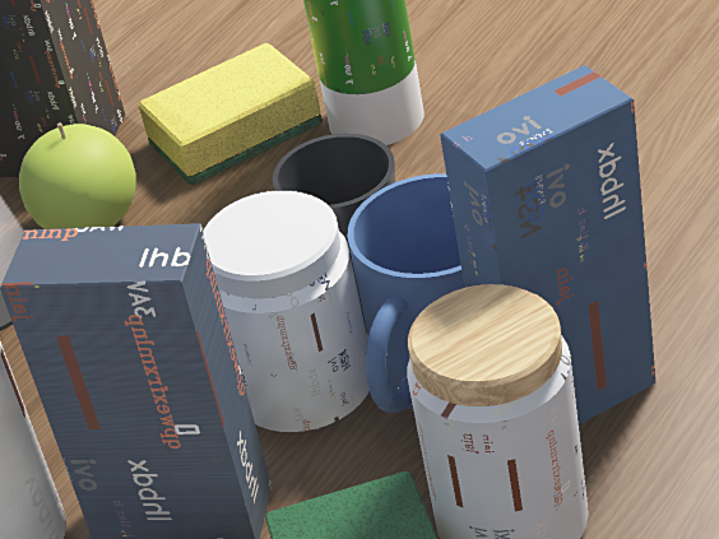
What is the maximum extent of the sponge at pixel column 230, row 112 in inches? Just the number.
4.2
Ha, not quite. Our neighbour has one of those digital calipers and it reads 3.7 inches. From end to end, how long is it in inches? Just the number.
3.7
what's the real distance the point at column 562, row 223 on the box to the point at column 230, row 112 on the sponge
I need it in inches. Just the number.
11.8
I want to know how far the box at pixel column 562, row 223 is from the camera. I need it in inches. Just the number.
28.8
